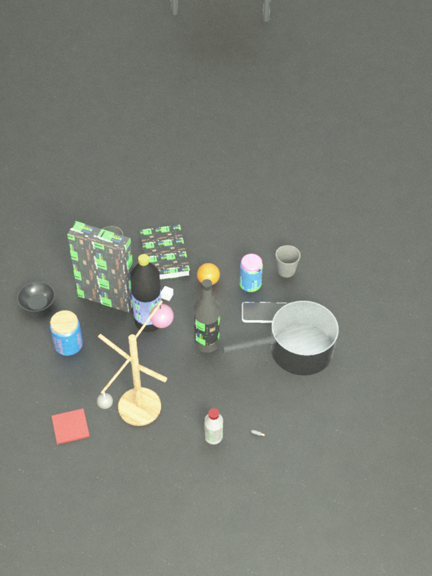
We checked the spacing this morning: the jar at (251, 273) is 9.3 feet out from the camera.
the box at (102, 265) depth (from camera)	8.9 feet
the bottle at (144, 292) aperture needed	0.3 feet
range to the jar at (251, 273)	9.3 feet
